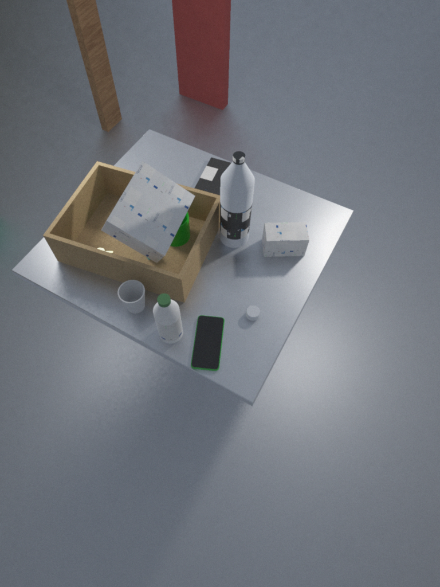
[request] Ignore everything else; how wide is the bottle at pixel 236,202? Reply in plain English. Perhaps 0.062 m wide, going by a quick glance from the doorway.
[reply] The bottle at pixel 236,202 has a width of 0.084 m.
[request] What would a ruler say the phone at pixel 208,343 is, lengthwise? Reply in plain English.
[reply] Along its longest axis, the phone at pixel 208,343 measures 0.148 m.
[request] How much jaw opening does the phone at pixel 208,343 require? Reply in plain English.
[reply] The phone at pixel 208,343 has a width of 0.07 m.
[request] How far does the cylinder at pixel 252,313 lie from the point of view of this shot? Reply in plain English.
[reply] The cylinder at pixel 252,313 is at a depth of 1.117 m.
